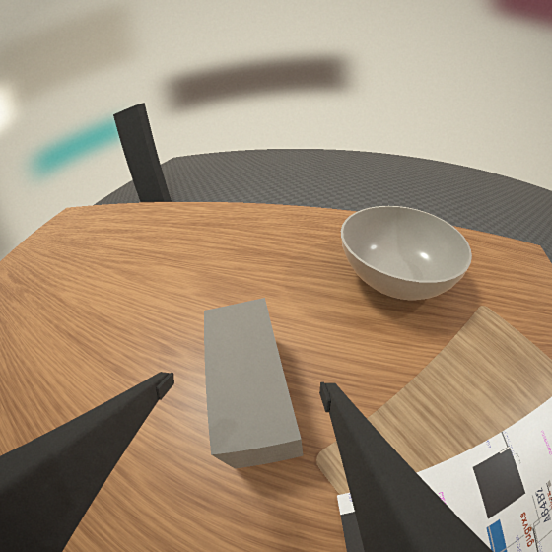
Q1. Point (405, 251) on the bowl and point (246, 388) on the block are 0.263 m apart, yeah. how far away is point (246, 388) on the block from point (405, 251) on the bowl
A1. 0.263 m, as you mentioned.

